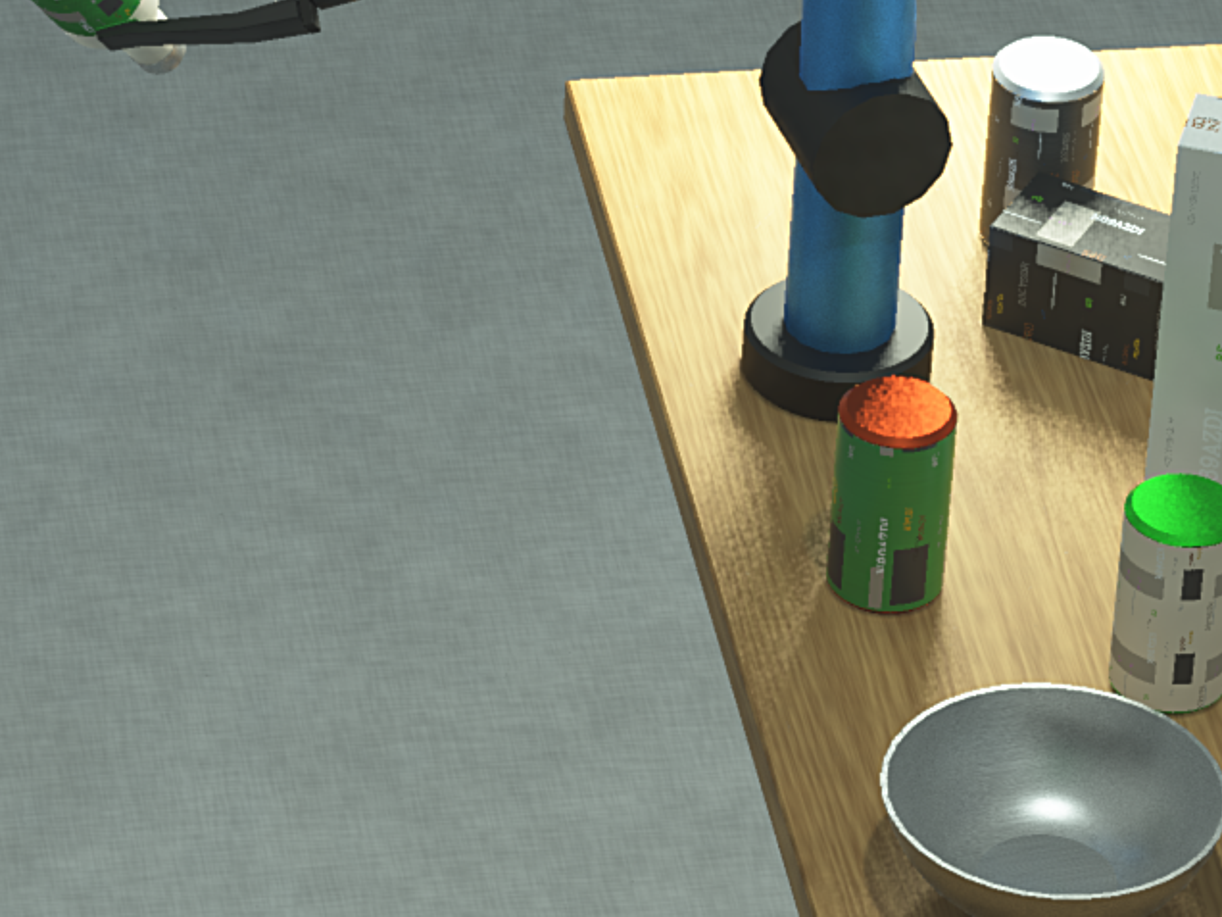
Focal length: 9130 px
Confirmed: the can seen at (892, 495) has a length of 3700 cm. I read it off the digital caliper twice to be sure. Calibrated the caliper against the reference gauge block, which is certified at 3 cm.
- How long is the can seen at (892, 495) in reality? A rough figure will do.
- 3700 cm can't be right. It looks like about 13 cm.
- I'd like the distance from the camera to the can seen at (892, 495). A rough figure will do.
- About 505 cm
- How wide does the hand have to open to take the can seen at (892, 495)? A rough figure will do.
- About 6 cm
